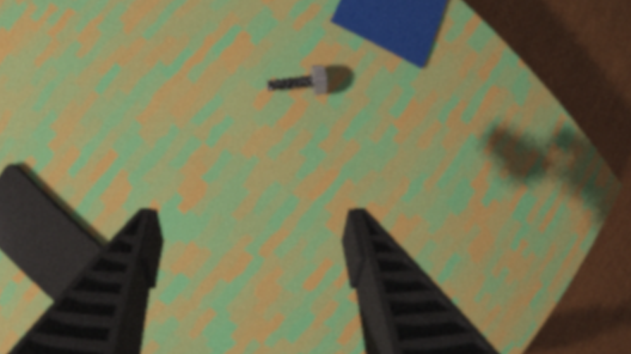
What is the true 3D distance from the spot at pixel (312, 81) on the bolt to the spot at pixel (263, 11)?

roughly 76 millimetres

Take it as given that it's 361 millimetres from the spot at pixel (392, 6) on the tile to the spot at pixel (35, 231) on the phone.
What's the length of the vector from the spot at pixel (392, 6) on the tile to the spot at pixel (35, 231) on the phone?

361 millimetres

